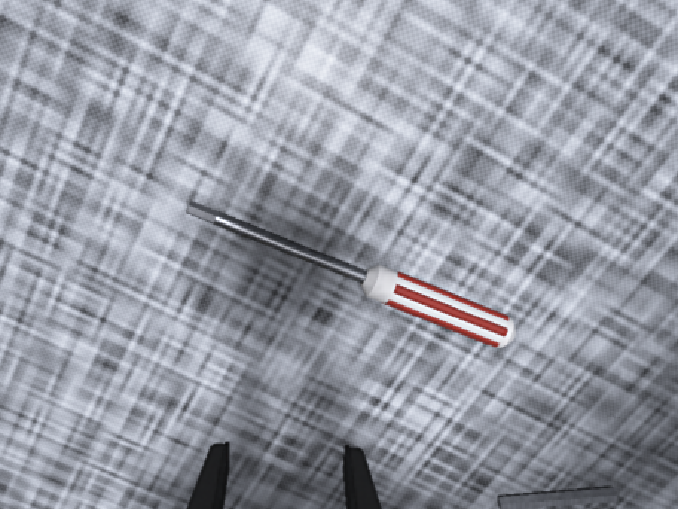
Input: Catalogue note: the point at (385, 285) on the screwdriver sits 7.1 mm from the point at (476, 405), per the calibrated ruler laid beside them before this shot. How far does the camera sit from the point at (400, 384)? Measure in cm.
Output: 23.9 cm
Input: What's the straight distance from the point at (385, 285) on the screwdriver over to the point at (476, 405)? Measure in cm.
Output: That 7.1 mm doesn't fit this picture. I'd estimate 7.1 cm.
